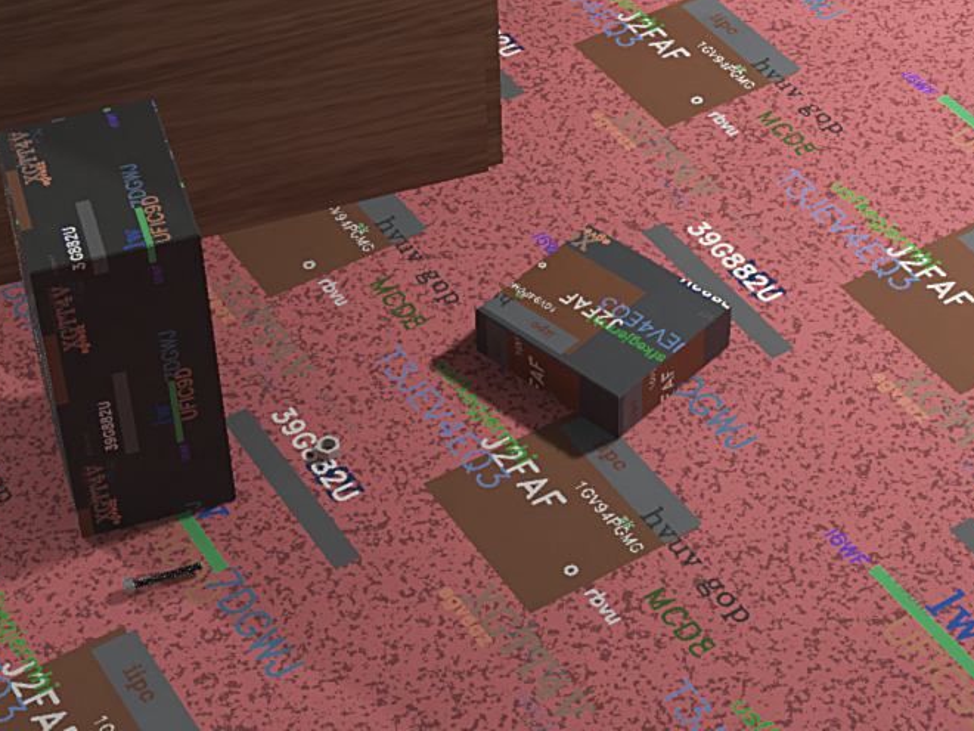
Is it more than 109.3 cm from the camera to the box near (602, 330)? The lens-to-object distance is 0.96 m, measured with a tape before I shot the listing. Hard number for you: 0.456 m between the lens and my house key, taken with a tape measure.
no
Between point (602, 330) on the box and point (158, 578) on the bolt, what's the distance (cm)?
19.7
